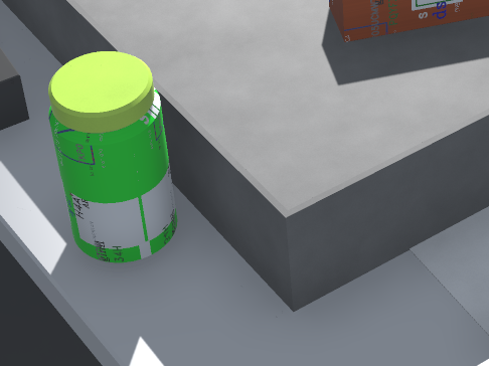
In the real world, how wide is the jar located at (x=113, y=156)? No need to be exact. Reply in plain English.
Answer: The true width of the jar located at (x=113, y=156) is 0.06 m.
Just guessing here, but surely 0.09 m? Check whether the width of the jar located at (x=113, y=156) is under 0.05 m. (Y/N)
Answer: N.
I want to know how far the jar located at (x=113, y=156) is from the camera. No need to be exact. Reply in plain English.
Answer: The camera sees the jar located at (x=113, y=156) at a depth of 0.83 m.
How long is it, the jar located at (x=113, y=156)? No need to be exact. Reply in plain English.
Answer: The overall length of the jar located at (x=113, y=156) works out to 0.13 m.
